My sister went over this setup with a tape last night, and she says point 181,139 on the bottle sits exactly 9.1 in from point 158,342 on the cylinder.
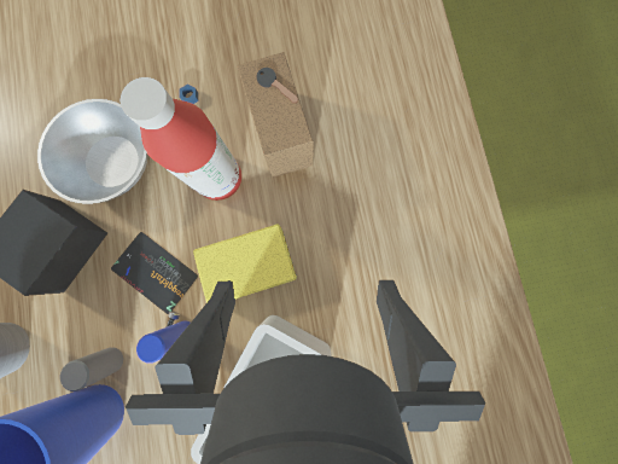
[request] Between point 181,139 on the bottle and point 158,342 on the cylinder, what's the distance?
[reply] 9.1 in
